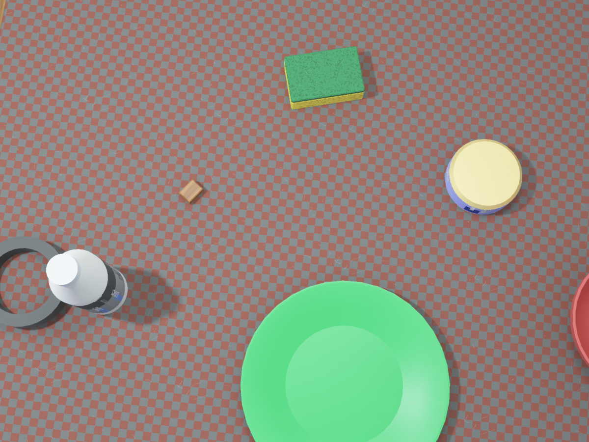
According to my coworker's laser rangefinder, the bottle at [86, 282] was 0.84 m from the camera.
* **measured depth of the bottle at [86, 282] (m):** 0.84
